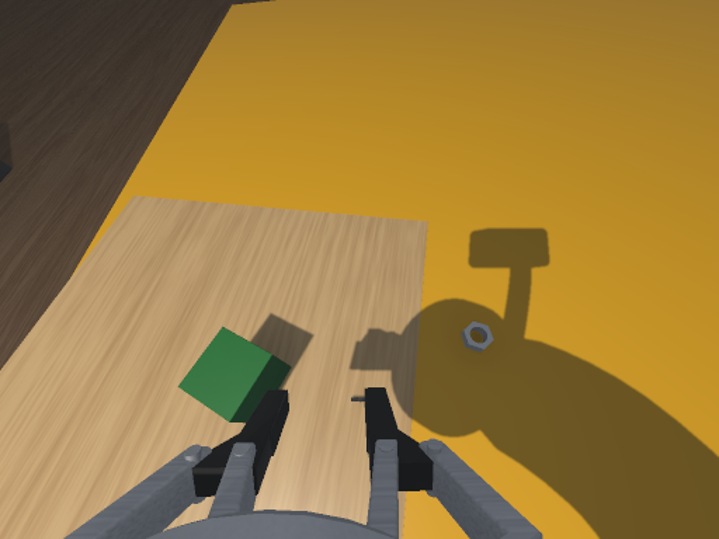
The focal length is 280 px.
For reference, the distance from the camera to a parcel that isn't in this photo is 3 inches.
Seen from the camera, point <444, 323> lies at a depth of 9 inches.
